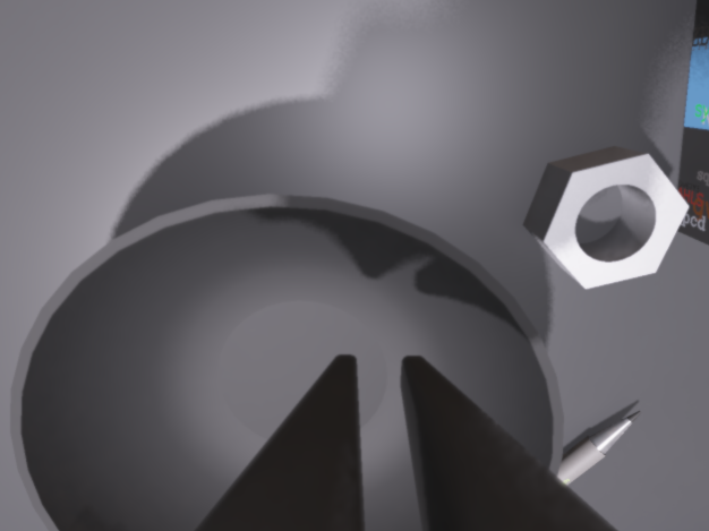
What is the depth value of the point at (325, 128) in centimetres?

Roughly 16.5 centimetres from the viewpoint.

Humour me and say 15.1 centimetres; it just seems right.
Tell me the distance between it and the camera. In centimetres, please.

16.5 centimetres or so.

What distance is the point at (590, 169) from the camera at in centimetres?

The camera is 15 centimetres from the point at (590, 169).

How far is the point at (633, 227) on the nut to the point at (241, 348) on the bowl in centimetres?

Somewhere around 14.2 centimetres.

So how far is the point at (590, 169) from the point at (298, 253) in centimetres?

Estimated: 9.4 centimetres.

